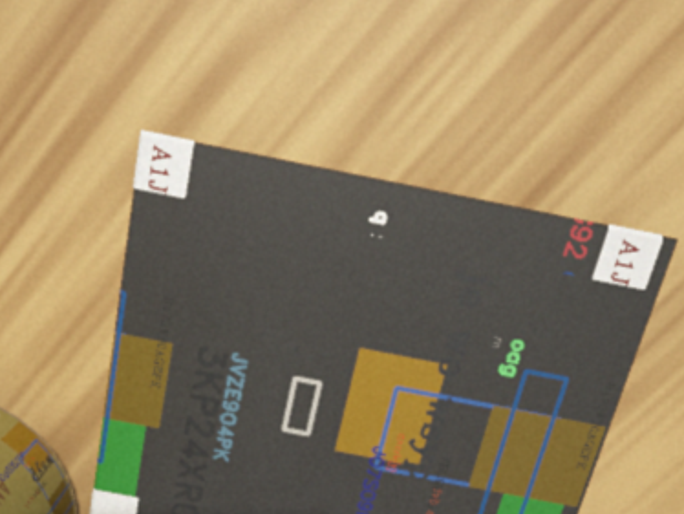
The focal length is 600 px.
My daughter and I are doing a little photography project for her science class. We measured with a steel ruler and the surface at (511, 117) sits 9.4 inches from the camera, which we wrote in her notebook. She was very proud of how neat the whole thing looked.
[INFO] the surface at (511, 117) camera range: 9.4 inches.
